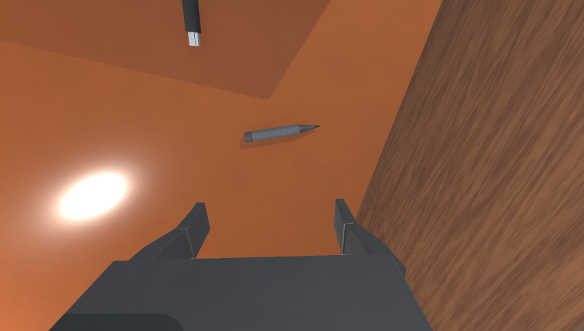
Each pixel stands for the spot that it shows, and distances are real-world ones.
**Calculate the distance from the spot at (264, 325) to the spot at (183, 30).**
Around 34.2cm, point to point.

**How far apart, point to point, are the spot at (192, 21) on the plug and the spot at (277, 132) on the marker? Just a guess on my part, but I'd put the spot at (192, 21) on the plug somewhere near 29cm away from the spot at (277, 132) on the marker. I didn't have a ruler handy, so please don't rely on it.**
About 17.3cm.

